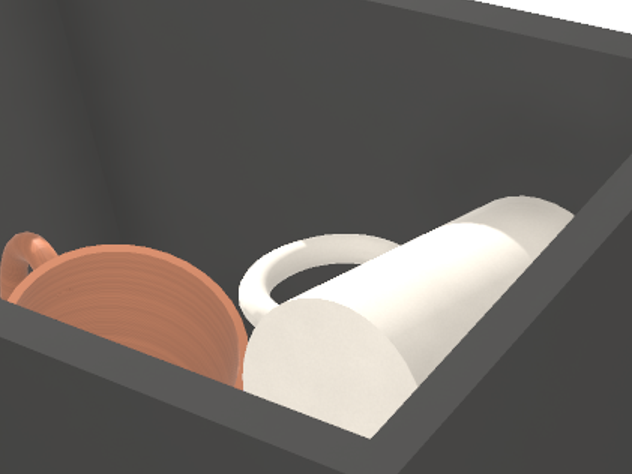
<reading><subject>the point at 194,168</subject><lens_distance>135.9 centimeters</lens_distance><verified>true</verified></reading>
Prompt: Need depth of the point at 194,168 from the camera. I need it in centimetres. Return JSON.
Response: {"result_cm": 135.9}

